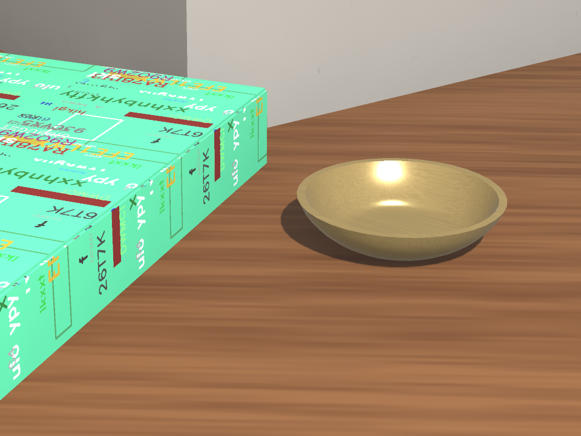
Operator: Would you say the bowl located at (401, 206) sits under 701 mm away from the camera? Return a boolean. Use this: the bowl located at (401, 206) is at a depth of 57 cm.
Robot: True
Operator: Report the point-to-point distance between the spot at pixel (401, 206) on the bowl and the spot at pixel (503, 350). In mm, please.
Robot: Around 111 mm
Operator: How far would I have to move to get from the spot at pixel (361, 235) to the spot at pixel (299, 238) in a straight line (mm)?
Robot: Around 44 mm
